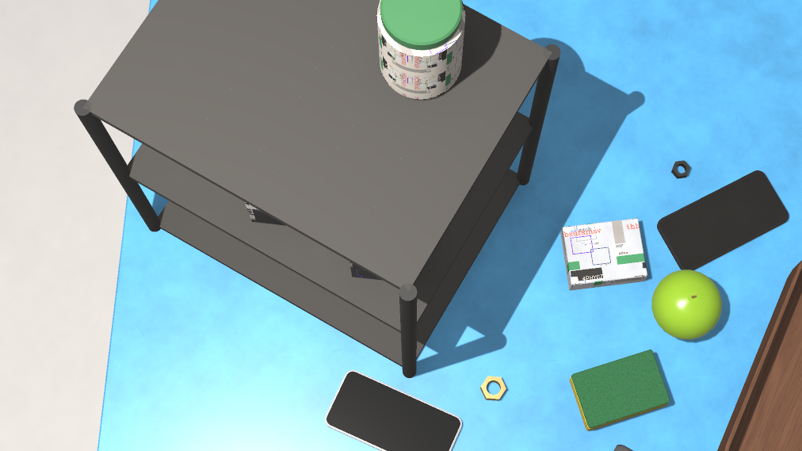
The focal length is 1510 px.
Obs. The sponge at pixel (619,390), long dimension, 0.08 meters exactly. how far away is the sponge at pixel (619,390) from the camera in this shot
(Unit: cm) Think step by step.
Real size ≈ 8.0 cm (your figure)
Endpoints: (577, 403), (661, 376)
Size in the image = sqrt((661 - 577)^2 + (403 - 376)^2) = 88 px
Depth = focal length * real size / size in the image = 1510 * 8.0 / 88 = 137.3 cm
